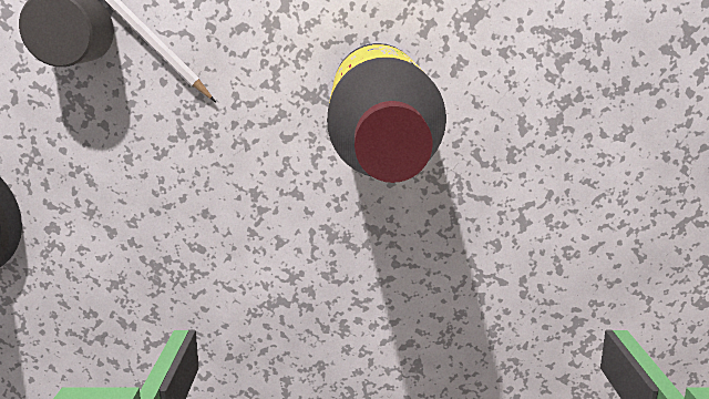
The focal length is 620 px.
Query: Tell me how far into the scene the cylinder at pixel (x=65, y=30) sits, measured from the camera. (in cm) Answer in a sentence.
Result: The camera is 34.5 centimetres from the cylinder at pixel (x=65, y=30).
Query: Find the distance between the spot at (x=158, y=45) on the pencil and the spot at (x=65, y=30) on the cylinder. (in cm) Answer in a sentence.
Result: I get 5.2 centimetres.
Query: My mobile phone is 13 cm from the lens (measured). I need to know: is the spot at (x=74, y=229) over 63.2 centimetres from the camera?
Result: no
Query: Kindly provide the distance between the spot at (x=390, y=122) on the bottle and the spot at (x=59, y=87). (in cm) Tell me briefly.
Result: roughly 25.6 centimetres
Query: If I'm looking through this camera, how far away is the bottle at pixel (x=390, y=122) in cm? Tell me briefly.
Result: Maybe 23.5 centimetres.
